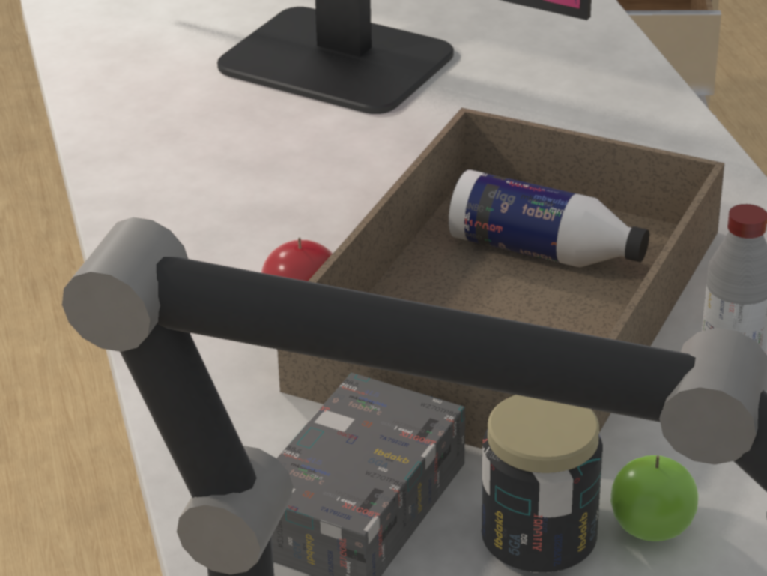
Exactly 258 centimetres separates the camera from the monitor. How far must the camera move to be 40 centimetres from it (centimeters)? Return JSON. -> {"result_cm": 218}
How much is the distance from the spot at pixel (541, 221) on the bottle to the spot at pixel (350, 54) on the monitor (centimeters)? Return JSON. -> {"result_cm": 57}
